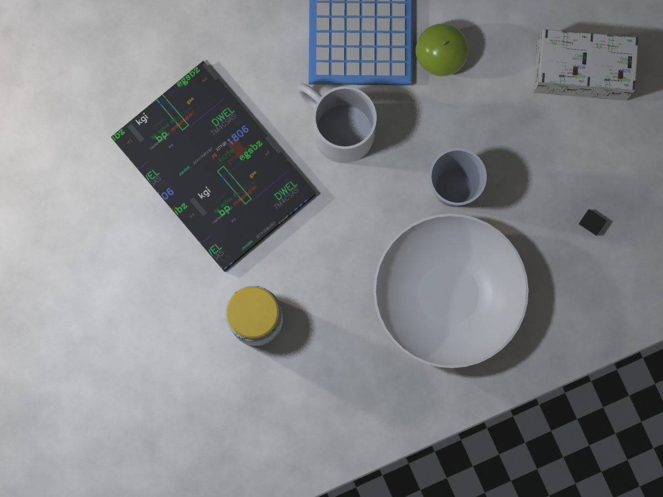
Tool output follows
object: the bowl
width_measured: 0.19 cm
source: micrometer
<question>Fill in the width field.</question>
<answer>About 0.19 m, going by the photo. Is 0.19 cm a typo?</answer>
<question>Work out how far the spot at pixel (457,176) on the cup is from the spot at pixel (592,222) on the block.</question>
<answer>0.18 m</answer>
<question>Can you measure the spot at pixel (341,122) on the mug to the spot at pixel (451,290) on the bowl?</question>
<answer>0.25 m</answer>
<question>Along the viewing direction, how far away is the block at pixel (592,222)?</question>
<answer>2.39 m</answer>
